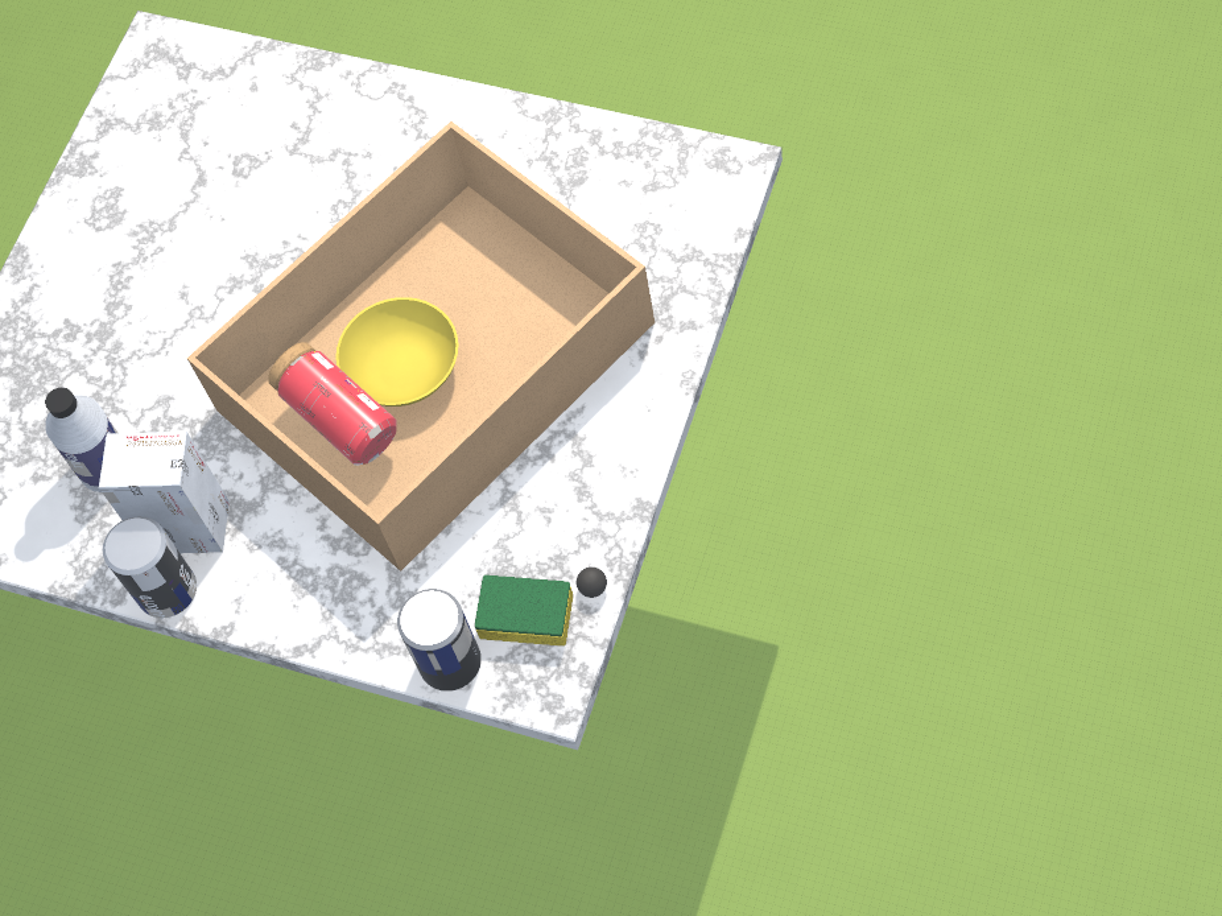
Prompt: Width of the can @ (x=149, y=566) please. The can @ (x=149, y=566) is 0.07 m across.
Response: 0.07 m.

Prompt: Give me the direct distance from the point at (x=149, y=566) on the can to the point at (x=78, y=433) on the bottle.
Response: 0.2 m.

